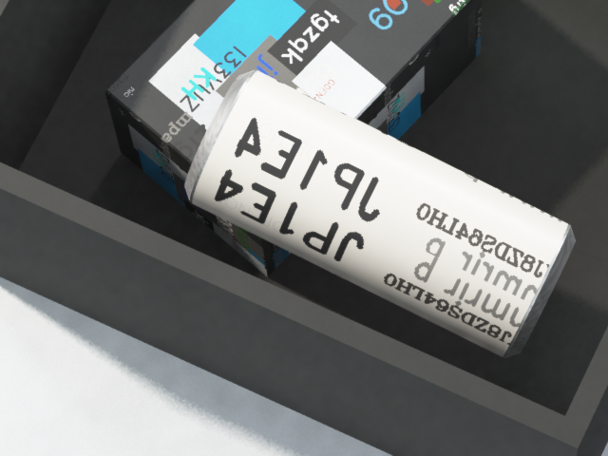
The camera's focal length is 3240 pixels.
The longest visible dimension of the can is 13.3 cm.
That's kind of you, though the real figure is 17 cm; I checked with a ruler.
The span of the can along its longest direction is 17 cm.
